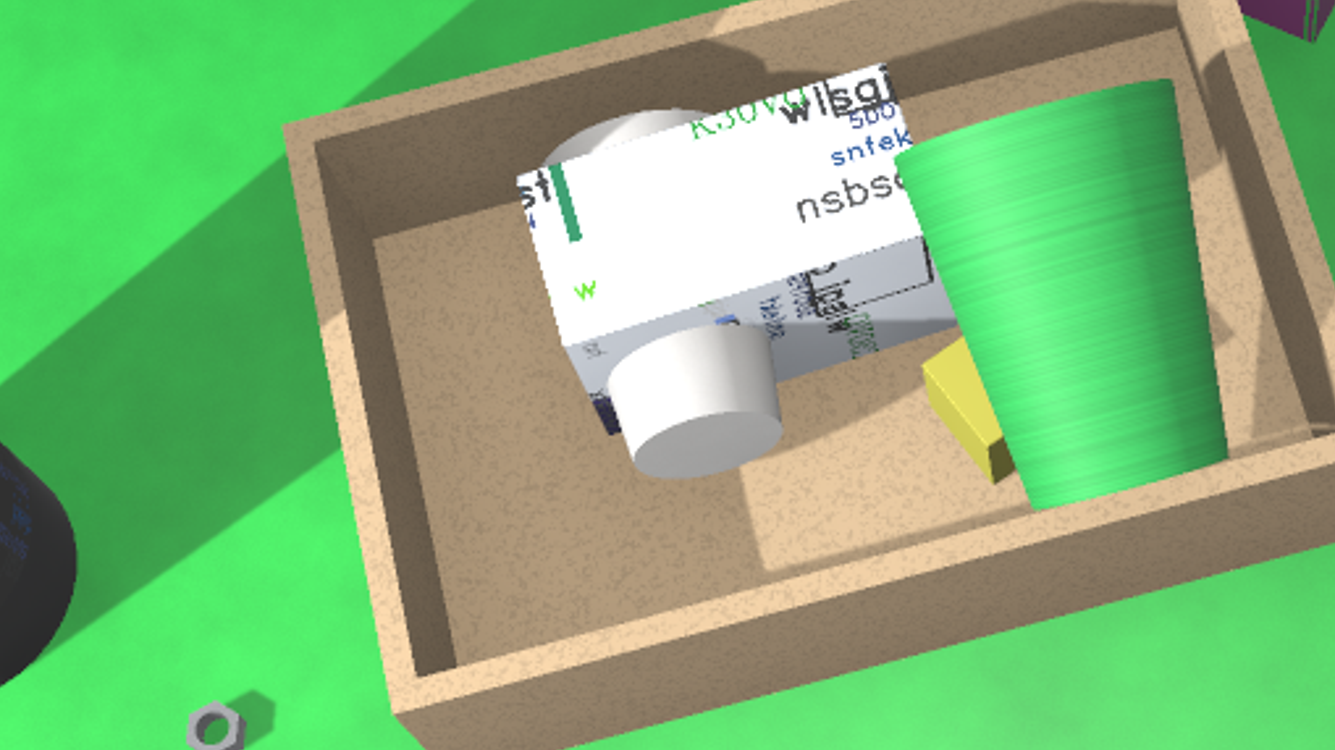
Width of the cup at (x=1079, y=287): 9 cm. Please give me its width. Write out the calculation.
Real size ≈ 9.0 cm (as stated)
So the width is 9.0 cm.
